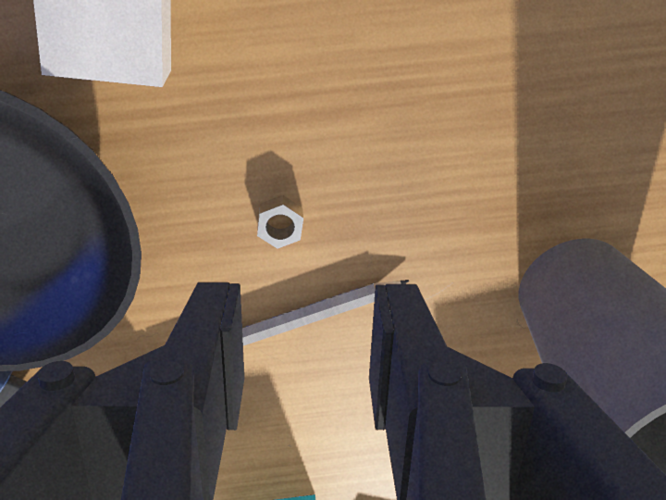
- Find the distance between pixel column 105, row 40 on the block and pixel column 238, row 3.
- 0.042 m
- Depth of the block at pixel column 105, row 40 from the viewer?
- 0.178 m
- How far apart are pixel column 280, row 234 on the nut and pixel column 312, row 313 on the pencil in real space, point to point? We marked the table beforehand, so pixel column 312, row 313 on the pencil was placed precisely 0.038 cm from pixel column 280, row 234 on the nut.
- 0.038 cm can't be right. It looks like about 0.038 m.
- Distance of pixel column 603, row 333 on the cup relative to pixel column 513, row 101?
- 0.085 m
